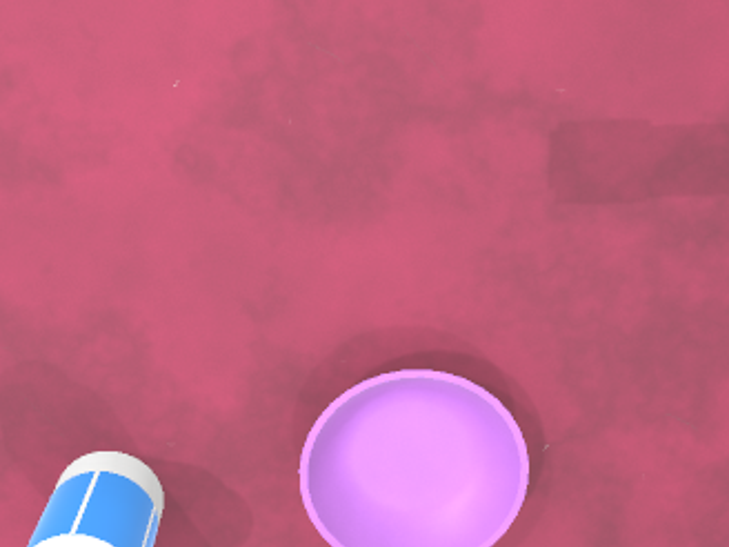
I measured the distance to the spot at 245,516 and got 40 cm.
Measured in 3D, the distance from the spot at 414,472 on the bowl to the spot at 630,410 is 8.7 cm.
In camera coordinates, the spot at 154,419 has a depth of 38.4 cm.
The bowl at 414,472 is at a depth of 39.2 cm.
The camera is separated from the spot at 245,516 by 40 cm.
